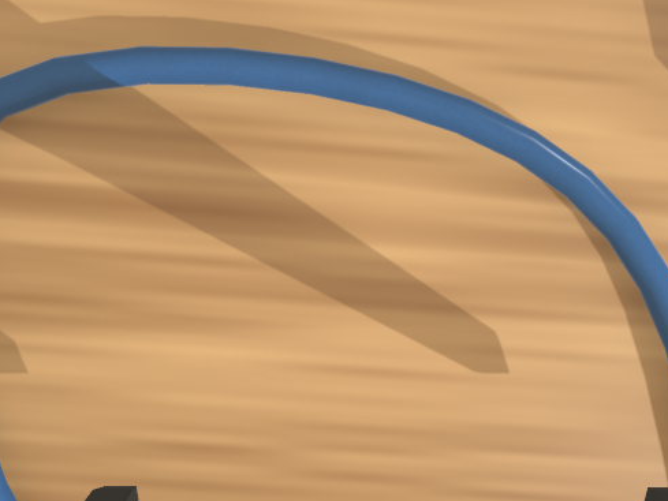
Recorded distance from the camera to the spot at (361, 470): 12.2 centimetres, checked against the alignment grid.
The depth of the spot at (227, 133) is 11.9 centimetres.
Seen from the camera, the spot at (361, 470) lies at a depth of 12.2 centimetres.
